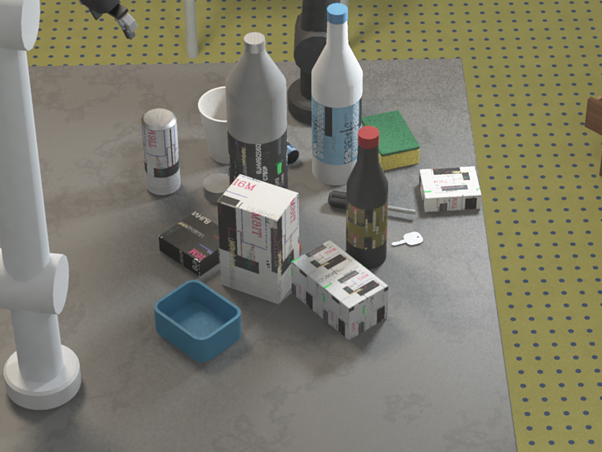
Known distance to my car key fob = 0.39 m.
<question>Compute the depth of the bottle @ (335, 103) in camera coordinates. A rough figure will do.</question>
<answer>2.8 m</answer>
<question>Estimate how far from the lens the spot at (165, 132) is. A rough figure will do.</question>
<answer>2.8 m</answer>
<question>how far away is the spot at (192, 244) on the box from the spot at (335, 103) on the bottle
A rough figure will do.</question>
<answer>0.3 m</answer>
